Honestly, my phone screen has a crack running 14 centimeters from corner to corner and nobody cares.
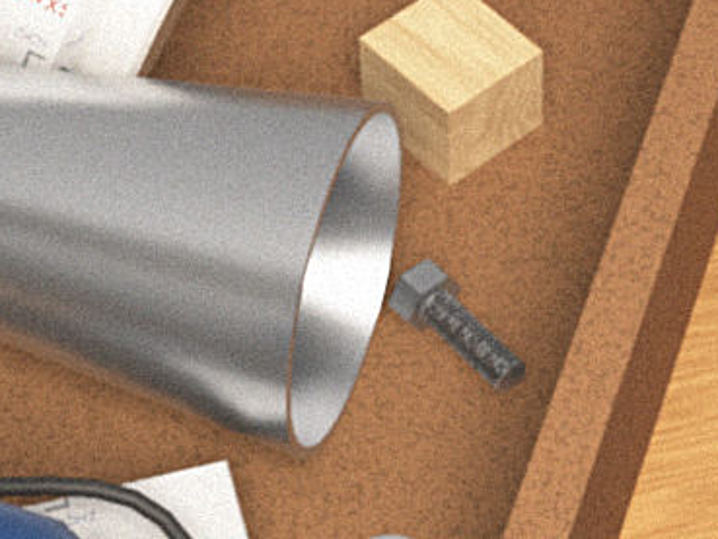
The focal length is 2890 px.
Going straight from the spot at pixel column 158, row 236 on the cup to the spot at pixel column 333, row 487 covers 8.7 centimeters.
